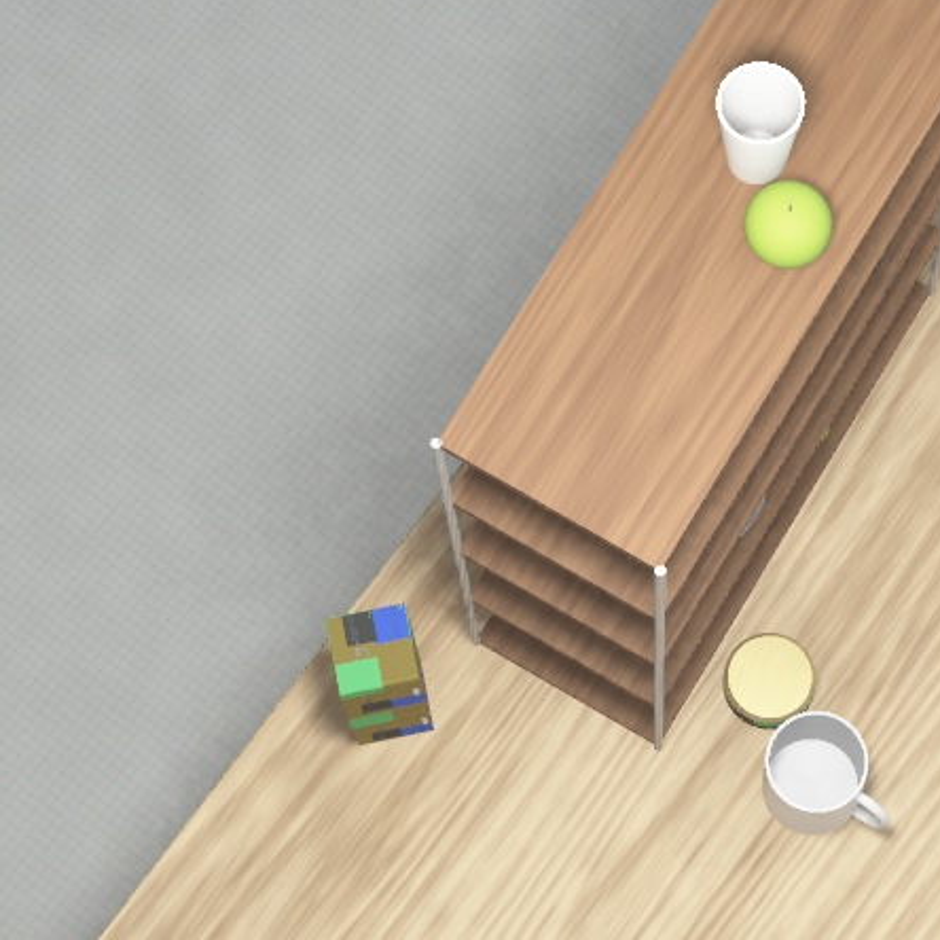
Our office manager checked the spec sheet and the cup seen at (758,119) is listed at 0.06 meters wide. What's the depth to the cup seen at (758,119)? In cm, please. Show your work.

Real size = 6.0 cm (from the question)
Edges: (720, 122), (799, 122)
Size in pixels = 799 - 720 = 79 px
Focal length: about 3450 px
Depth = focal length * real size / size in pixels = 3450 * 6.0 / 79 = 262.0 cm
